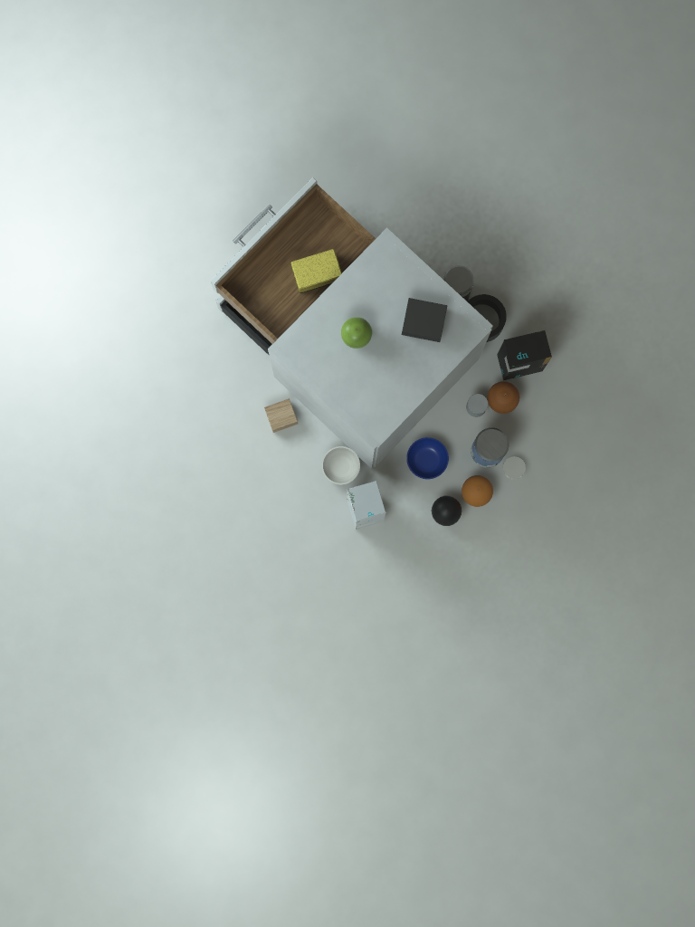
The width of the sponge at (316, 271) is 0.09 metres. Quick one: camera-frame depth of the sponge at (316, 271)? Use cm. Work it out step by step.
True size ≈ 9.0 cm (as stated)
Opposite edges: (295, 277), (338, 264)
Apparent size = √((338 - 295)² + (277 - 264)²) = 45 px
Focal length ≈ 1580 px
Depth = focal length · true size / apparent size = 1580 · 9.0 / 45 = 316.0 cm
